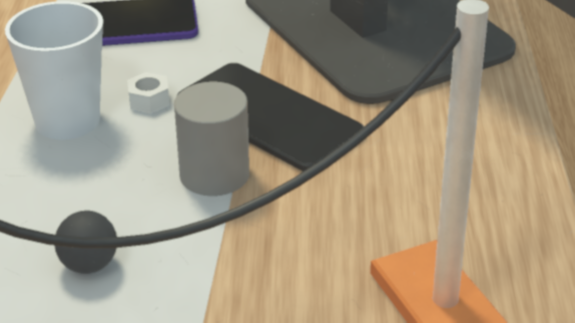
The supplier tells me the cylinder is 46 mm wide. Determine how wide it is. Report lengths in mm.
46
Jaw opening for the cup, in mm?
56
